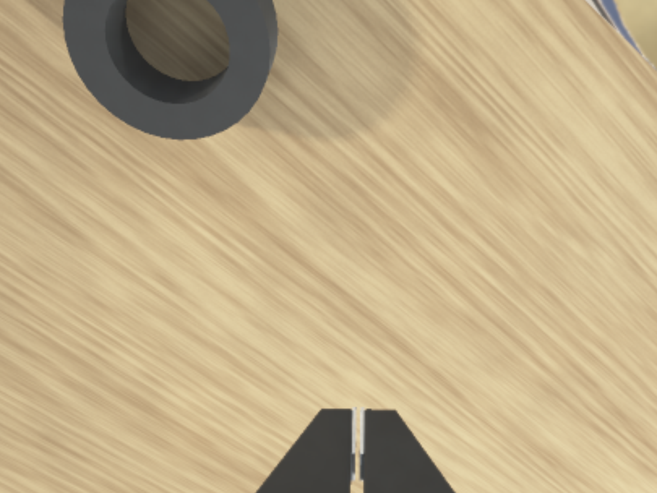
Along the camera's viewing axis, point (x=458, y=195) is 23.3 centimetres out.
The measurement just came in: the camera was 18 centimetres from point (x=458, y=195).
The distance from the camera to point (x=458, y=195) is 18 centimetres.
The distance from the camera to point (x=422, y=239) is 18.7 centimetres.
